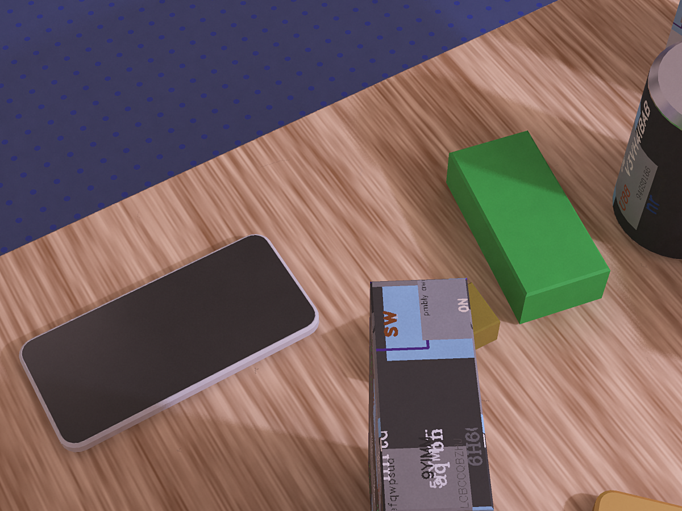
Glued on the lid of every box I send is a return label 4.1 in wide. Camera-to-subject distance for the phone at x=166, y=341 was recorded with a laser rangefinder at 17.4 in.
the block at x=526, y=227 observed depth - 17.7 in.
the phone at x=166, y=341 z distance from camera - 17.4 in.
